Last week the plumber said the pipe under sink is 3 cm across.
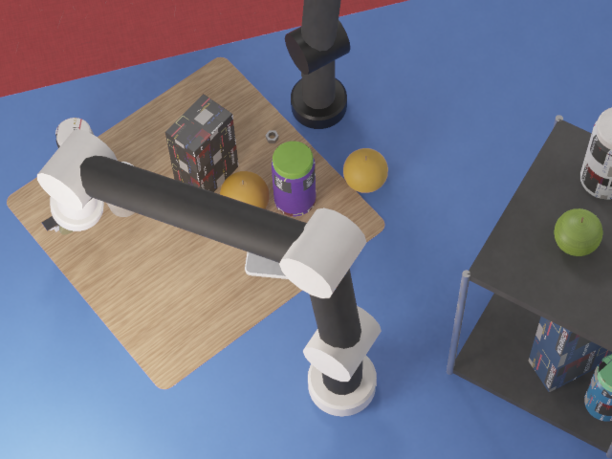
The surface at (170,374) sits 222 cm from the camera.
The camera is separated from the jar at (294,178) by 224 cm.
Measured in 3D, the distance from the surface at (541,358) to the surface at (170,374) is 57 cm.
